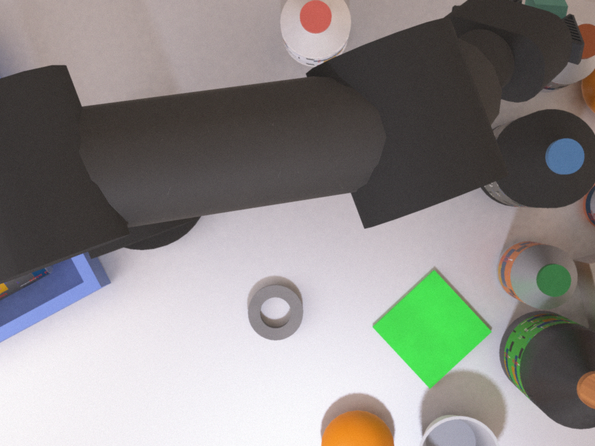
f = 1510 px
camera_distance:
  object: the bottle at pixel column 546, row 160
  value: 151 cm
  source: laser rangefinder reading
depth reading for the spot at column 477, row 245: 186.4 cm.
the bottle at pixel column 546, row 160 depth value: 151 cm.
